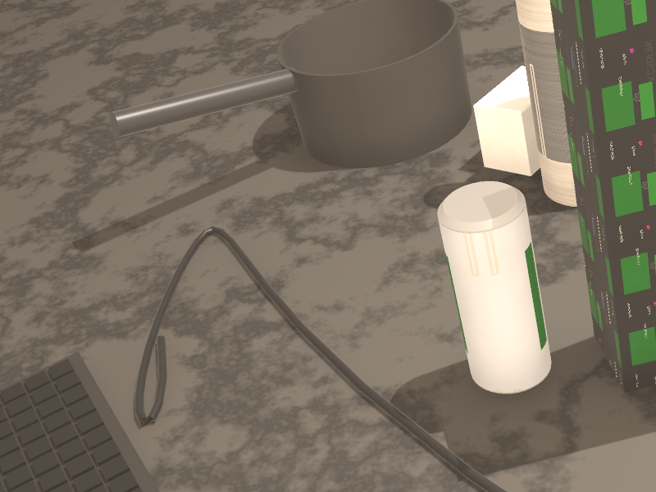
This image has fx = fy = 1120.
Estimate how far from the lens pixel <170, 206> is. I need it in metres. 1.042 m
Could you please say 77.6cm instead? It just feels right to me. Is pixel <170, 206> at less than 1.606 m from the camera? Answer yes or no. Yes
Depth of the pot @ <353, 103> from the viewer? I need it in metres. 0.978 m
